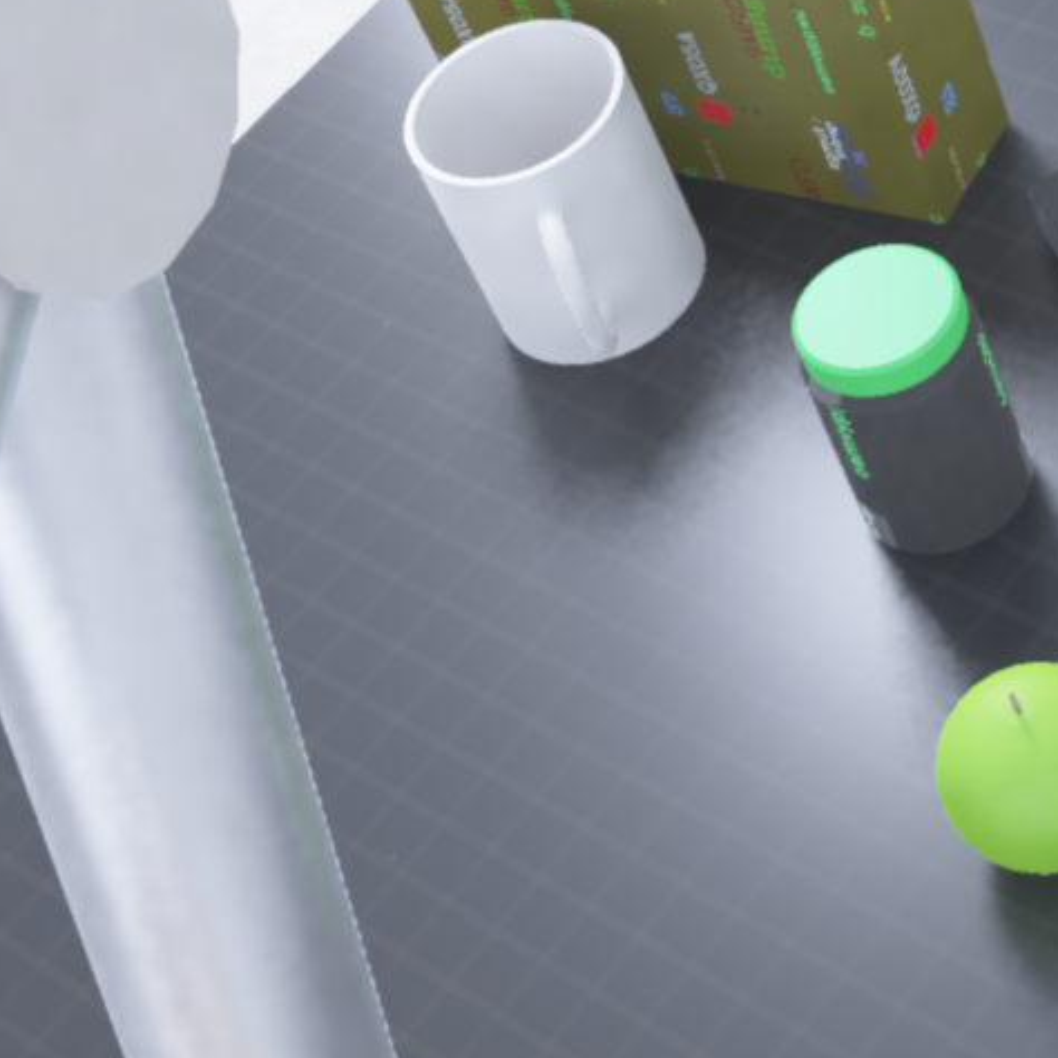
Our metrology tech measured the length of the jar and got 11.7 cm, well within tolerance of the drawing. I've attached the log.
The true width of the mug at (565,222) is 8.9 cm.
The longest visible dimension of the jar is 11.7 cm.
